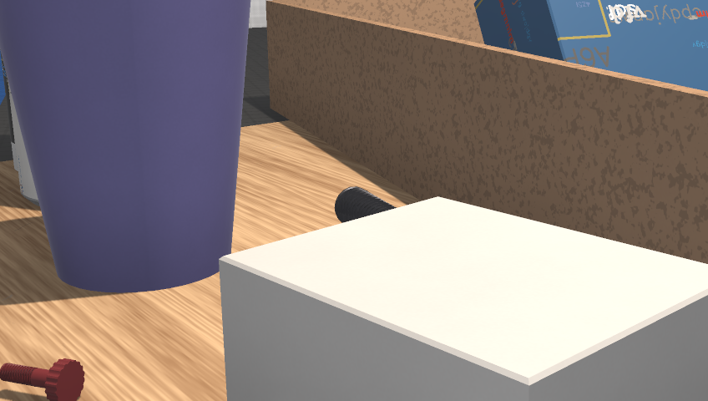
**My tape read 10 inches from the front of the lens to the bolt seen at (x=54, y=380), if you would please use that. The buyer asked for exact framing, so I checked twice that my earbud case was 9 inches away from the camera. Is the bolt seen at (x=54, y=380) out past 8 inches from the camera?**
Yep

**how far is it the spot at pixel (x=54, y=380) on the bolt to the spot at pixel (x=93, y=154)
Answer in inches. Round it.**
About 4 inches

